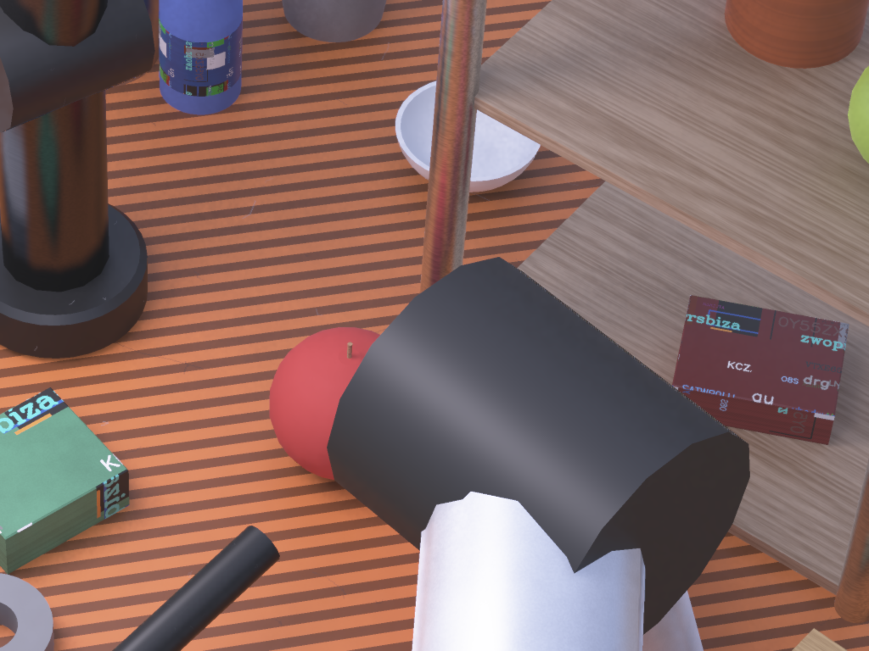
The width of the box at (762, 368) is 0.09 meters.
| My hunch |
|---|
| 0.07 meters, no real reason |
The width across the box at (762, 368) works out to 0.09 meters.
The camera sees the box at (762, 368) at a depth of 1.84 meters.
